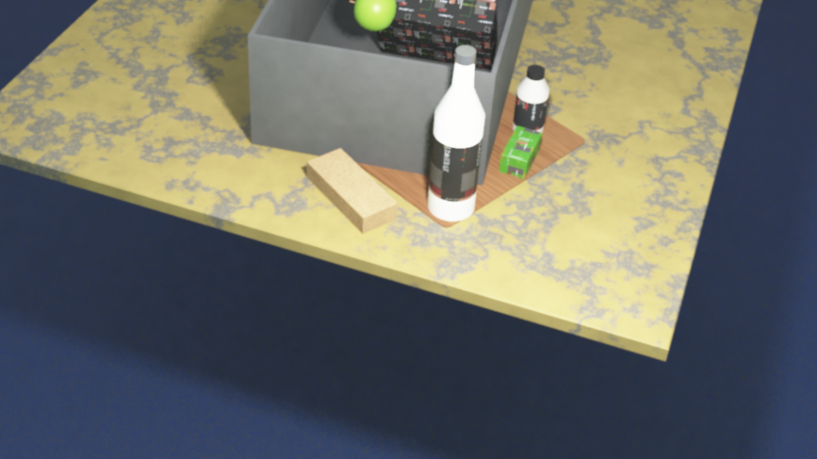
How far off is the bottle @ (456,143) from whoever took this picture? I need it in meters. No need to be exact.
1.9 m
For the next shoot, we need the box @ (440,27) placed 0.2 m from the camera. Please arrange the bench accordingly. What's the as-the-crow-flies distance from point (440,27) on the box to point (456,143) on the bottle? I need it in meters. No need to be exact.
0.4 m
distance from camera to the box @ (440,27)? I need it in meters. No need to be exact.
2.2 m
